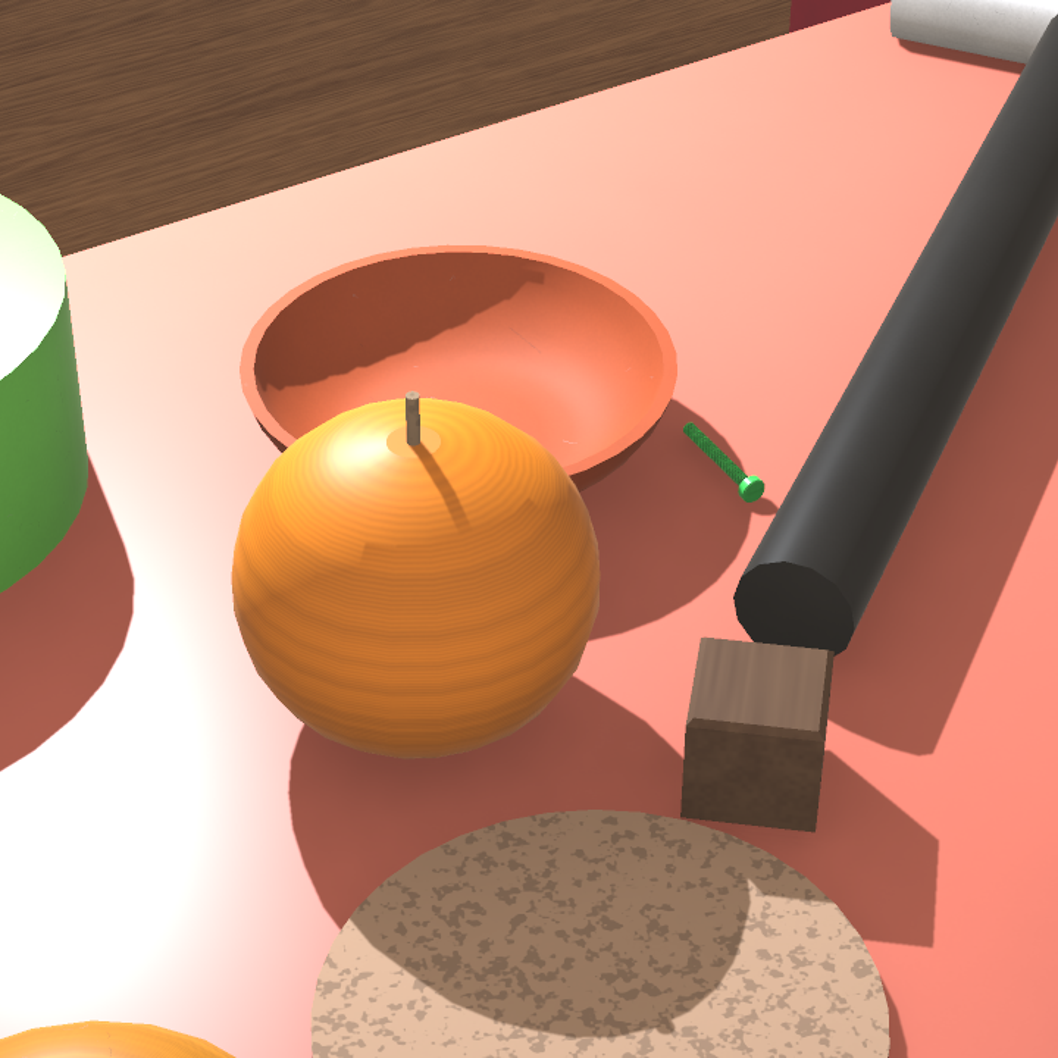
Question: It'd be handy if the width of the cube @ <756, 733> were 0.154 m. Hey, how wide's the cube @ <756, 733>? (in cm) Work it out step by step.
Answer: Depth ≈ 47.5 cm
Edge pixels: (687, 726), (824, 741)
Size in pixels = √((824 − 687)² + (741 − 726)²) = 138 px
Focal length ≈ 2660 px
Physical size = depth × size in pixels ÷ focal length = 47.5 × 138 ÷ 2660 = 2.5 cm
